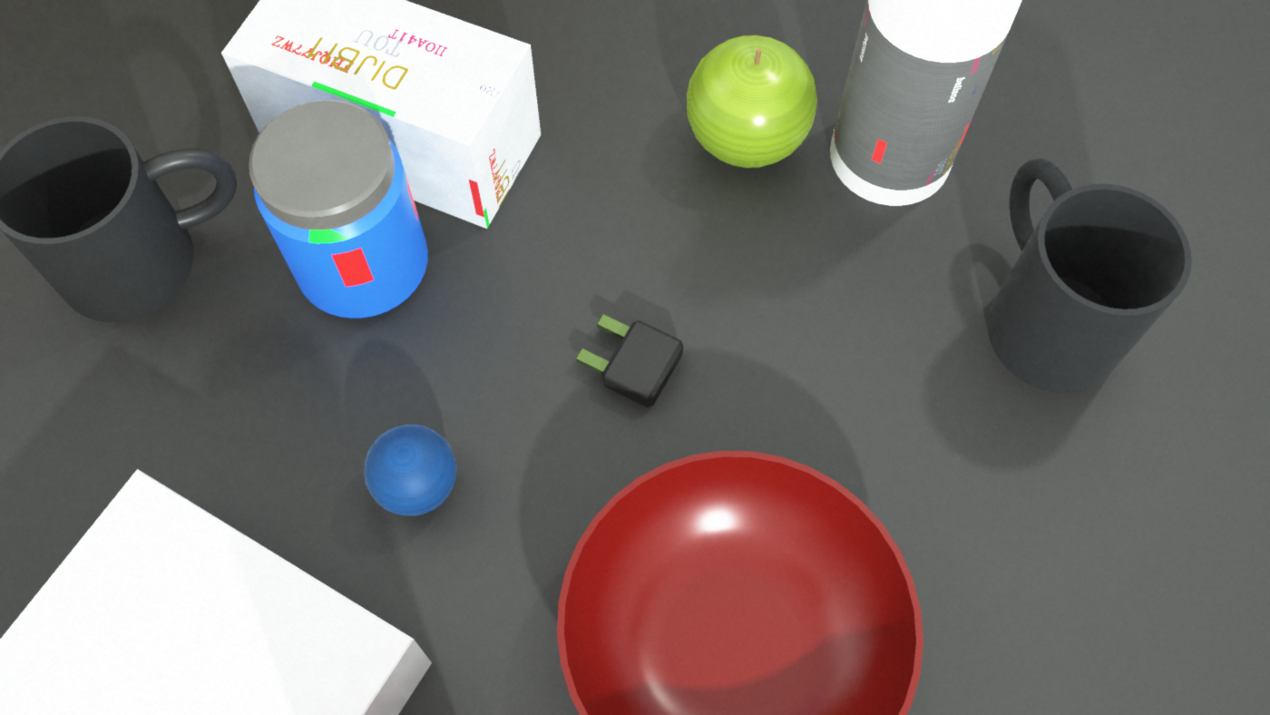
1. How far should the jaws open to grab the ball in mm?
I'd say 41 mm.
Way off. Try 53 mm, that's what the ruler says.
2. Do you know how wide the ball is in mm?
Using the given value, 53 mm.
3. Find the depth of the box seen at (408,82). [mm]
The camera is 766 mm from the box seen at (408,82).
